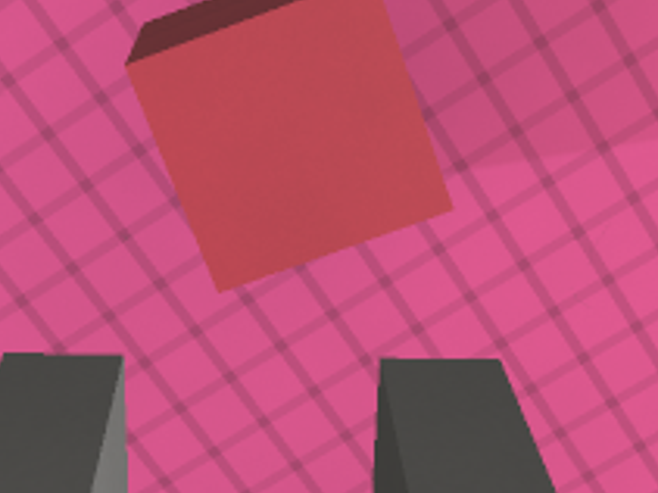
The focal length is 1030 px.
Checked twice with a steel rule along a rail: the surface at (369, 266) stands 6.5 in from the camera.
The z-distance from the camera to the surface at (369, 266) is 6.5 in.
